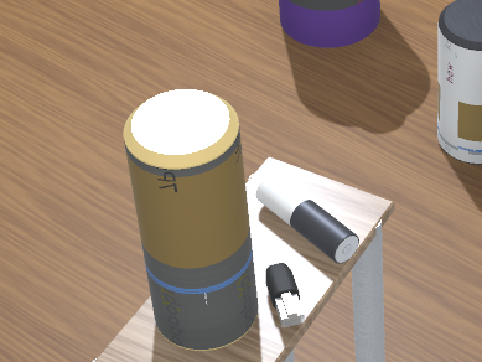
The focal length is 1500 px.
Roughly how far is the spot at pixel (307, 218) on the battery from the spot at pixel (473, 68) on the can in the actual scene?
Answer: 32.9cm
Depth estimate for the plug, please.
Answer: 76.7cm
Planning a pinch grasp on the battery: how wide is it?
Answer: 1.8cm
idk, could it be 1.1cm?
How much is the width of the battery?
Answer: 1.8cm
